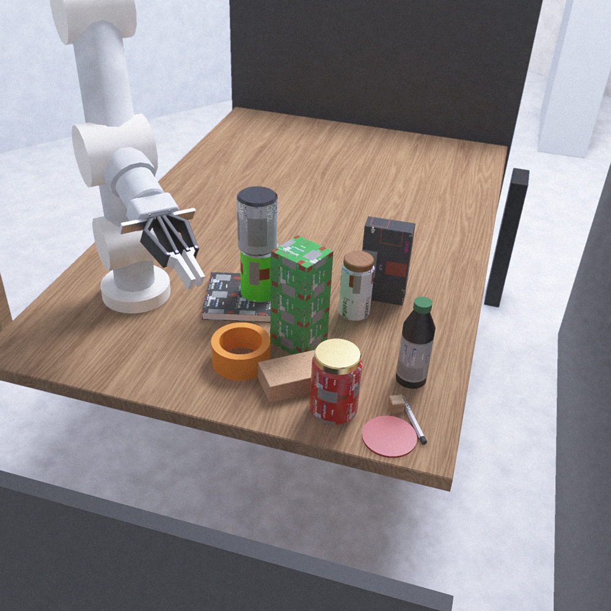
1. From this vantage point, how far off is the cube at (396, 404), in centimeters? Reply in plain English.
The cube at (396, 404) sits 118.5 cm from the camera.
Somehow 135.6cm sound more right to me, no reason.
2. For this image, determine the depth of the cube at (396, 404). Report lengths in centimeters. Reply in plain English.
The cube at (396, 404) is at a depth of 118.5 cm.
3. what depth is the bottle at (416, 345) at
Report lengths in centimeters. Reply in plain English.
The depth of the bottle at (416, 345) is 119.1 cm.
